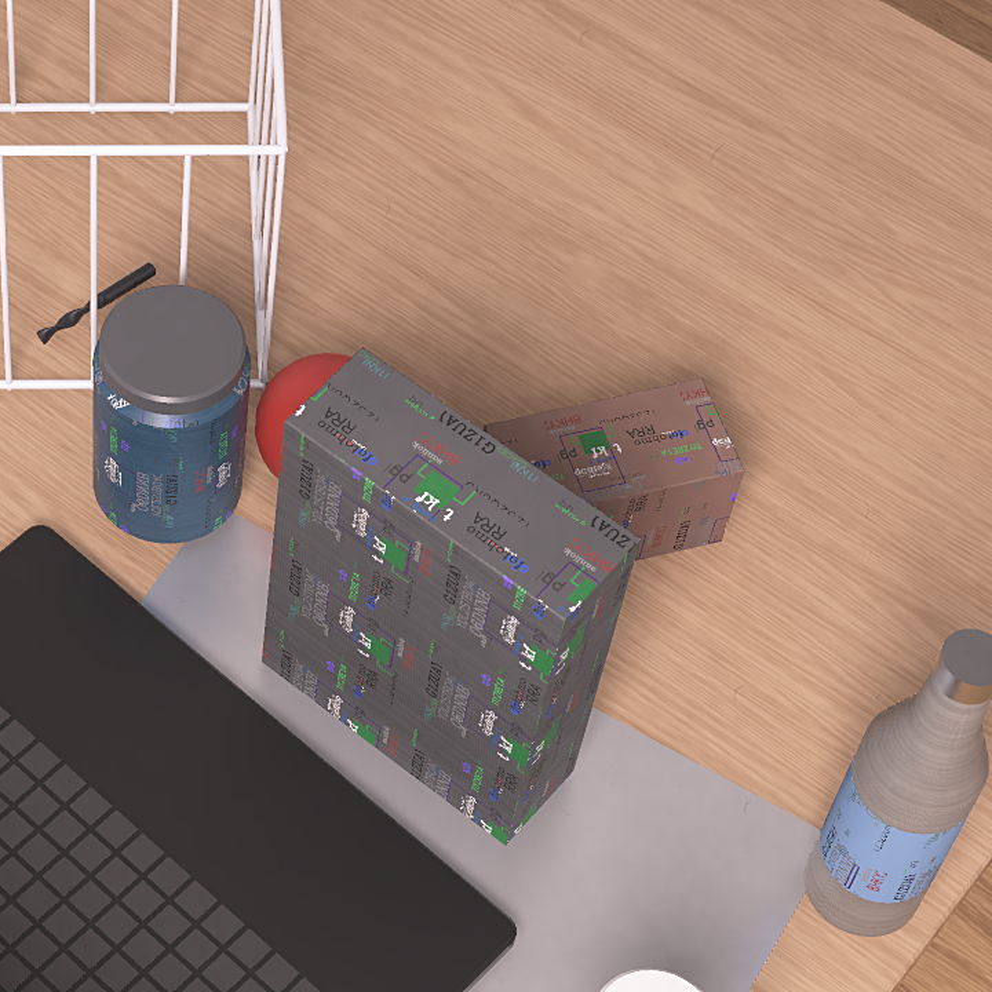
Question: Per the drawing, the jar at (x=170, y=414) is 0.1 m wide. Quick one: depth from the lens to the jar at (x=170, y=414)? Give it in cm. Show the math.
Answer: Actual size: about 10.0 cm (given)
Edge pixels: (93, 414), (247, 414)
Size in the image = 247 - 93 = 154 px
Focal length: about 2890 px
Depth = focal length * actual size / size in the image = 2890 * 10.0 / 154 = 187.7 cm
